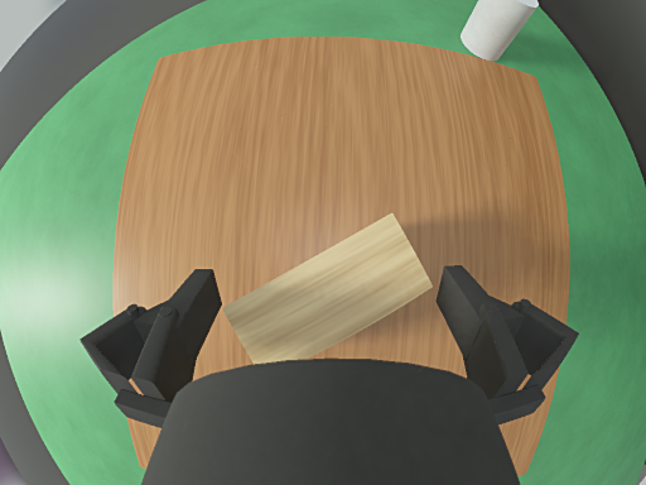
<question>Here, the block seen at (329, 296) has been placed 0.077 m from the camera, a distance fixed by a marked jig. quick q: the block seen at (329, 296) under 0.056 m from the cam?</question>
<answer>nope</answer>
